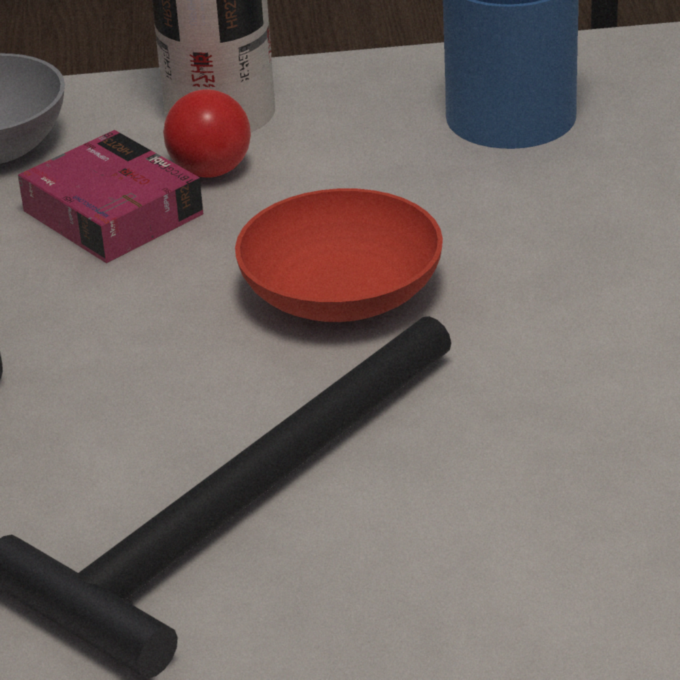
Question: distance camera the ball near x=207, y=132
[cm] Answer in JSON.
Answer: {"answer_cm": 133.8}

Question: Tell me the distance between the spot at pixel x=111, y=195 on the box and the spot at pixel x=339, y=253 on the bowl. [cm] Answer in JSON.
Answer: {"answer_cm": 14.9}

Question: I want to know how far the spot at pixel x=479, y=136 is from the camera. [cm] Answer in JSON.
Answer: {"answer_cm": 138.8}

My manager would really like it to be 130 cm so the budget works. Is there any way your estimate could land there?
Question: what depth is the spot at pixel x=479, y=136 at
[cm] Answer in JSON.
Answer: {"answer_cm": 138.8}

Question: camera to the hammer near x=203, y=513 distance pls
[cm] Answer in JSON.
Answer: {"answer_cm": 106.7}

